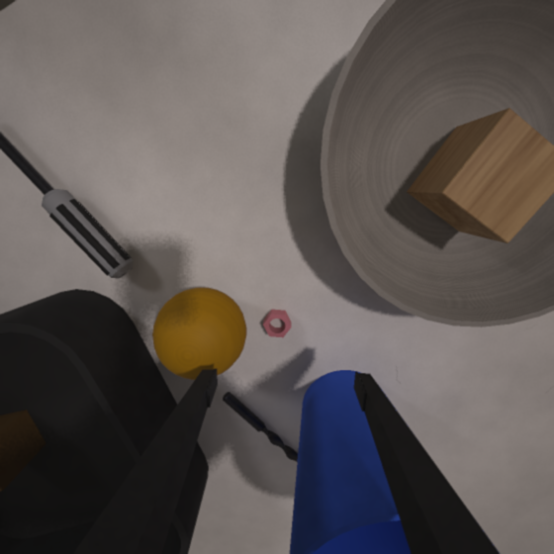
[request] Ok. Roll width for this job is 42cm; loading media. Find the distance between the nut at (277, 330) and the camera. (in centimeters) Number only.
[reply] 20.1
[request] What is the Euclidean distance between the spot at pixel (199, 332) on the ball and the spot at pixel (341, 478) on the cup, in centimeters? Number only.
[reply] 9.1
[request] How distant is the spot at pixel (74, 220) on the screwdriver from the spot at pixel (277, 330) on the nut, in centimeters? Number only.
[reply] 13.7
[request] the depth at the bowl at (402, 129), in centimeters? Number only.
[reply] 16.6
